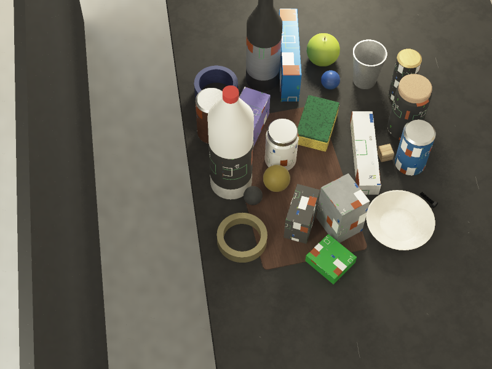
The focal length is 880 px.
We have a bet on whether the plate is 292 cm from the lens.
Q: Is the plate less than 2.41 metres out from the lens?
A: Yep
